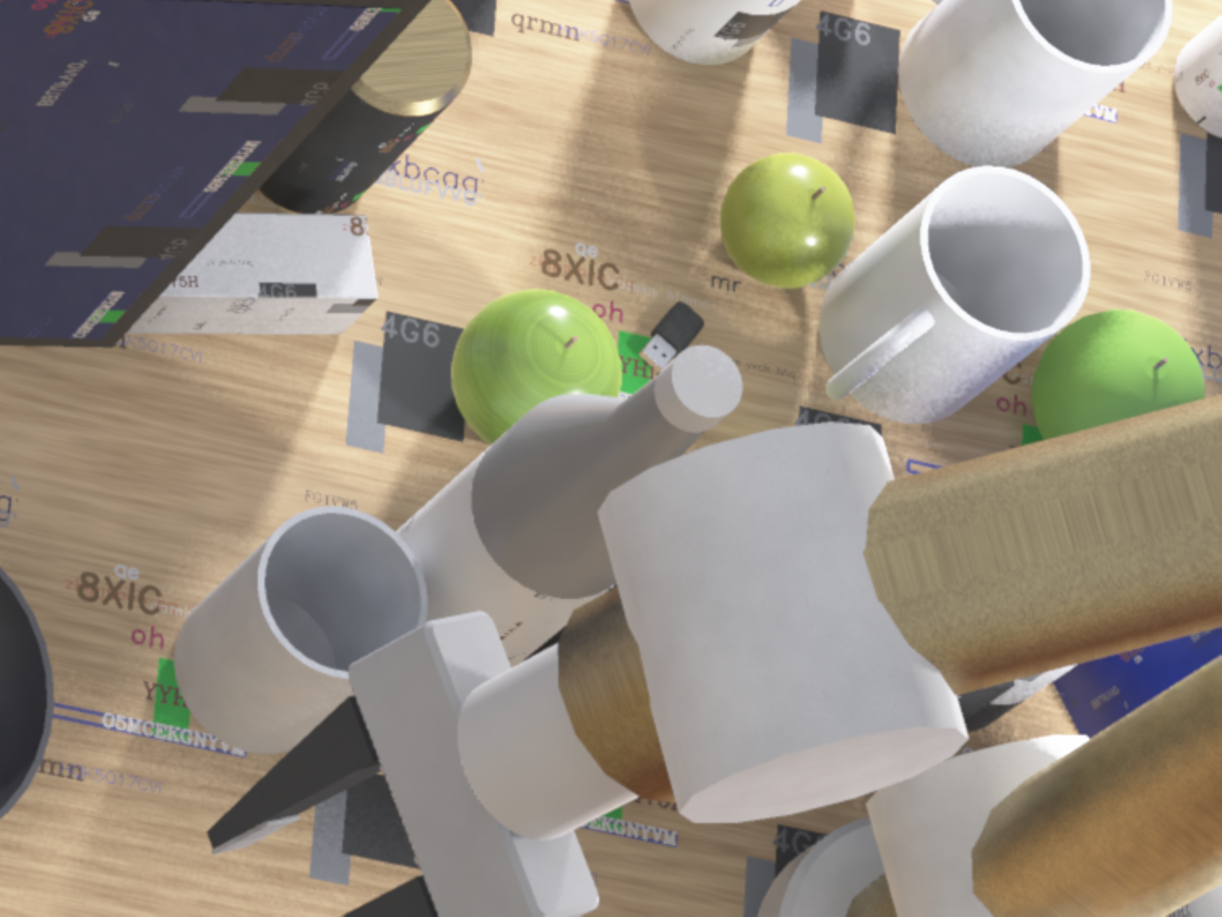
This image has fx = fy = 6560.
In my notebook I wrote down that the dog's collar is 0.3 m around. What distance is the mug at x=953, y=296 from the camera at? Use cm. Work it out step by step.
Actual size: about 7.9 cm
Endpoints: (888, 232), (1006, 370)
Apparent size = sqrt((1006 - 888)^2 + (370 - 232)^2) = 182 px
Depth = focal length * actual size / apparent size = 6560 * 7.9 / 182 = 284.7 cm
